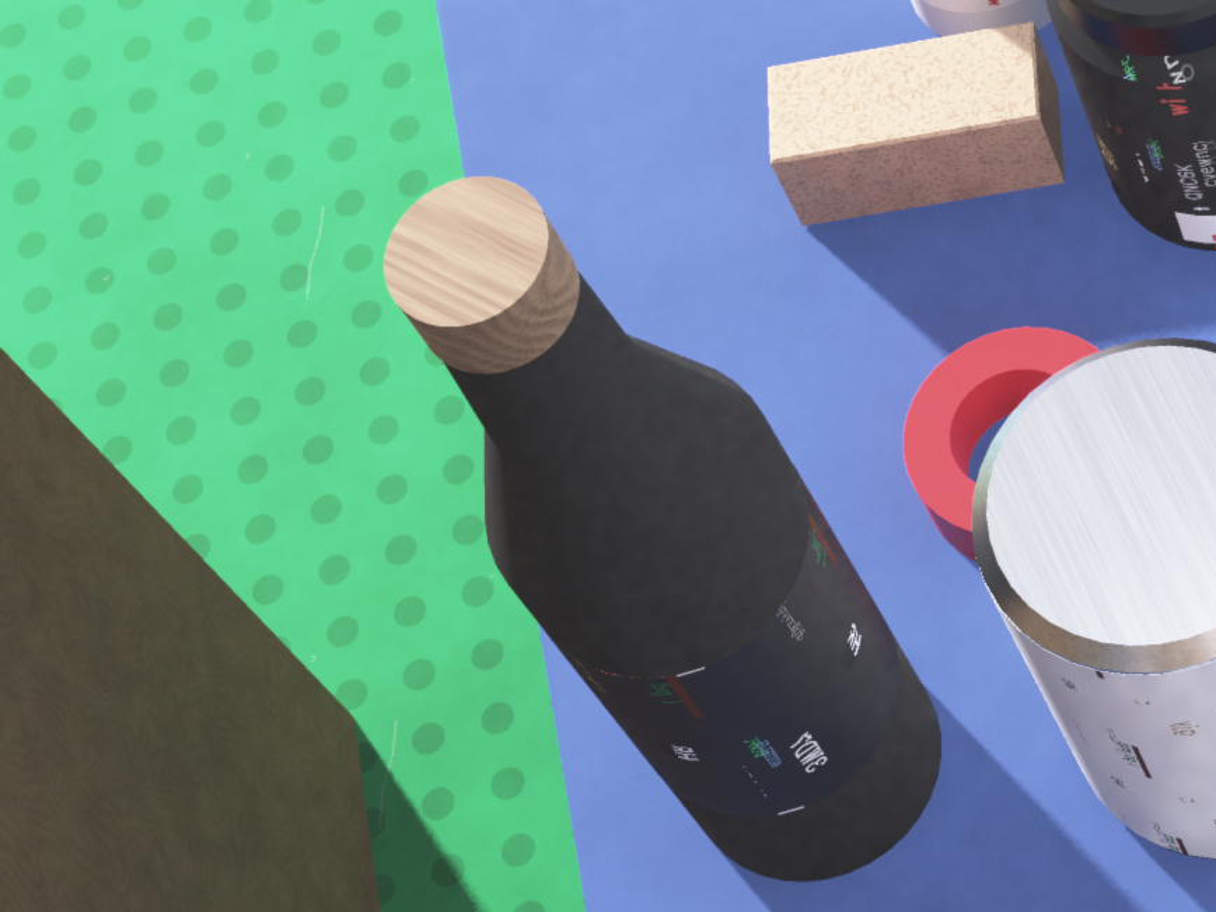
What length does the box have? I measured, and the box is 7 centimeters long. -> I'll go with the given 7 centimeters.
